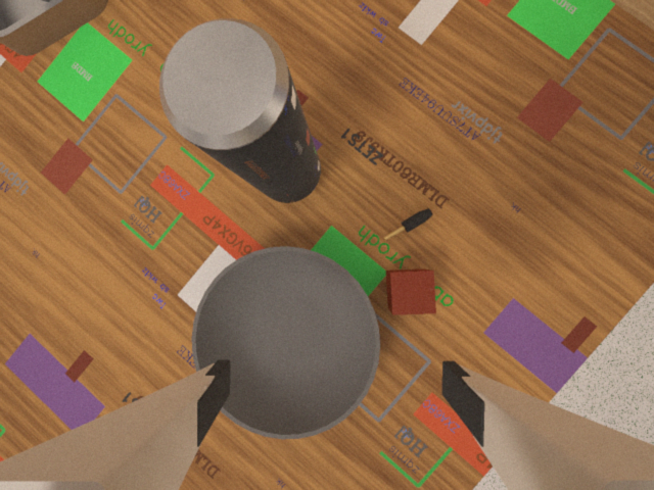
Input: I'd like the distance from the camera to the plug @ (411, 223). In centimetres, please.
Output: About 23.4 cm.
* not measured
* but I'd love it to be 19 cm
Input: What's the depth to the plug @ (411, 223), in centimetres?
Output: It's 23.4 cm away.
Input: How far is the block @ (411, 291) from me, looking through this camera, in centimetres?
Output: About 21.3 cm from the camera.
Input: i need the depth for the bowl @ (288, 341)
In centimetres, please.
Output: Its depth is about 24.4 cm.
